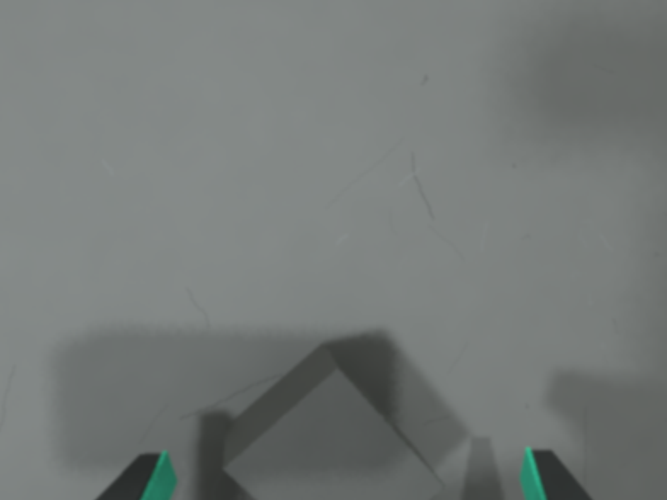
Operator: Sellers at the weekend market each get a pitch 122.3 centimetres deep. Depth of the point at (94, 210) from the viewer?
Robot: 15.5 centimetres
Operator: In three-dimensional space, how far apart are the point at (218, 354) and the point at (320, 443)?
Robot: 4.5 centimetres
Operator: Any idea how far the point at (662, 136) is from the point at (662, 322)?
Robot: 7.1 centimetres
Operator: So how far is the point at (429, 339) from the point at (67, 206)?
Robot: 11.6 centimetres
